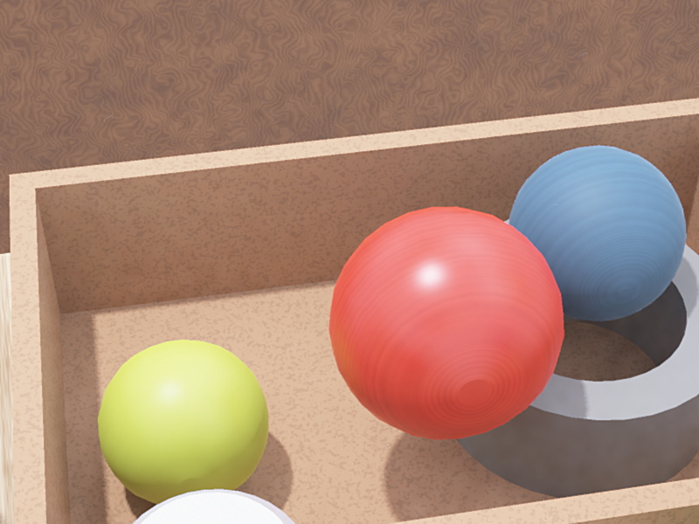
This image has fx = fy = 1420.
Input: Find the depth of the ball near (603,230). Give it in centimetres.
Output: 50.6 cm
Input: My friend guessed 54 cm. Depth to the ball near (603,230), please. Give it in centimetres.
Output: 50.6 cm
